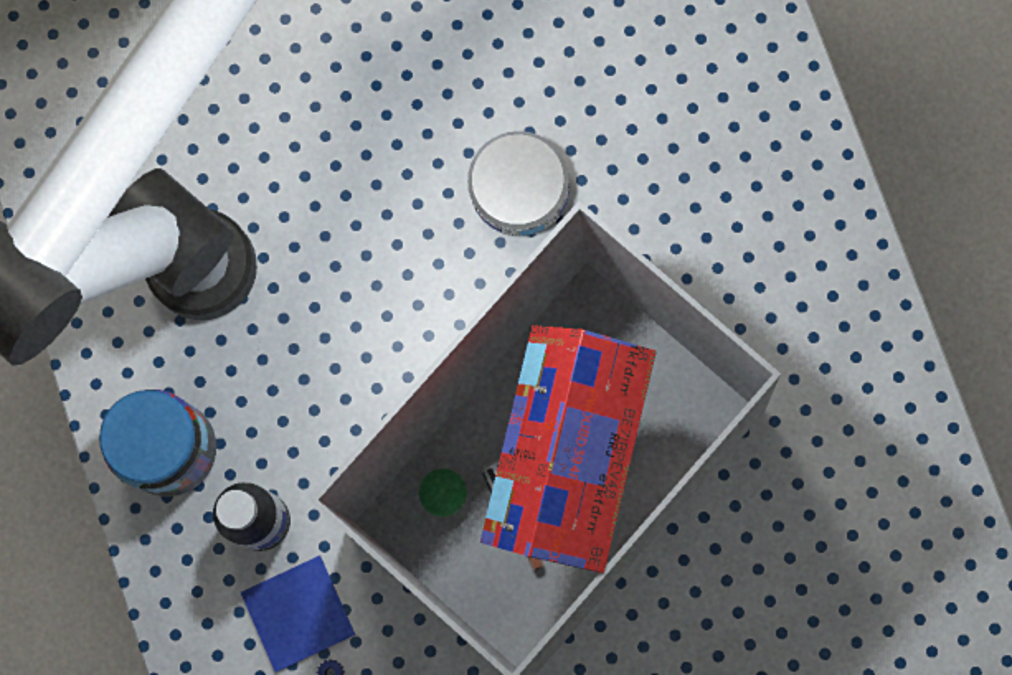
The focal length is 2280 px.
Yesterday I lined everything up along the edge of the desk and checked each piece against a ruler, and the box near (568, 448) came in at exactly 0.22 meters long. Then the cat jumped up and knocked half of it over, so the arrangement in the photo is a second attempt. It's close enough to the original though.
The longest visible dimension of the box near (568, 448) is 0.22 meters.
